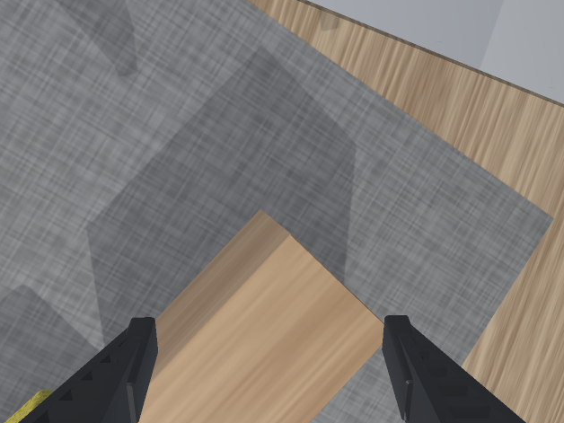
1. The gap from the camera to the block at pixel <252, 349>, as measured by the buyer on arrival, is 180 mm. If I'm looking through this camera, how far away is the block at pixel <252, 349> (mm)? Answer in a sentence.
It's 180 mm away.
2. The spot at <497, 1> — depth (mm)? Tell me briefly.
1091 mm.
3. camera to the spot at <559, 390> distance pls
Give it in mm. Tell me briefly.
271 mm.
